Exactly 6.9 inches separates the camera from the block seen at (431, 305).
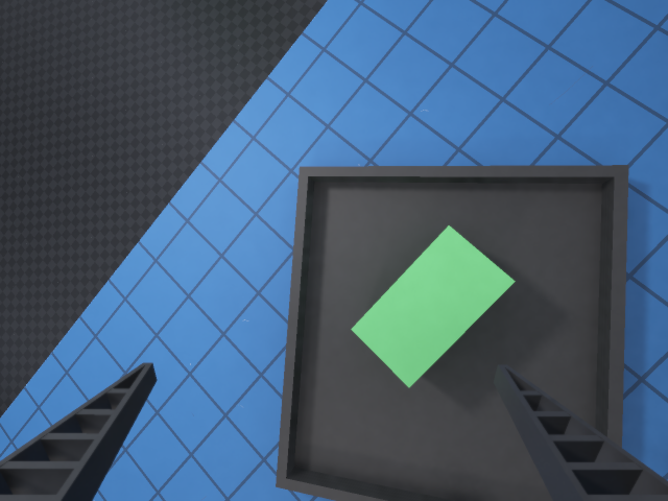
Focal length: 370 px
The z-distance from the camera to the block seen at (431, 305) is 6.9 inches.
